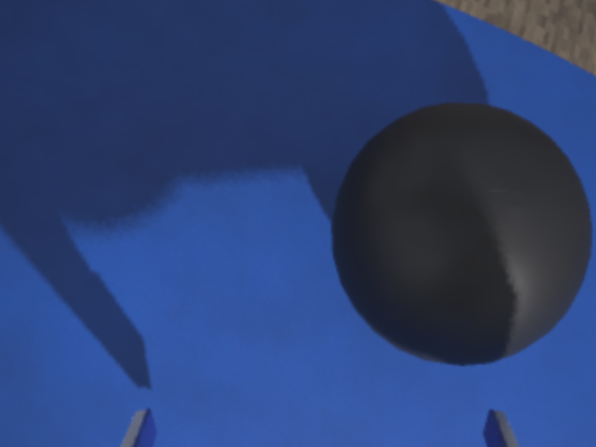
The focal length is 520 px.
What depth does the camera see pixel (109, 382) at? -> around 14.9 centimeters
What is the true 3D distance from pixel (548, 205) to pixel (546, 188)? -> around 0.4 centimeters
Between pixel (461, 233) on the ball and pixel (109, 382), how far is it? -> around 11.5 centimeters
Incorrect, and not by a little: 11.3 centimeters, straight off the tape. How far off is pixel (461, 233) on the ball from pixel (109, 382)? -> 11.3 centimeters
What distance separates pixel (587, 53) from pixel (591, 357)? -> around 122.6 centimeters
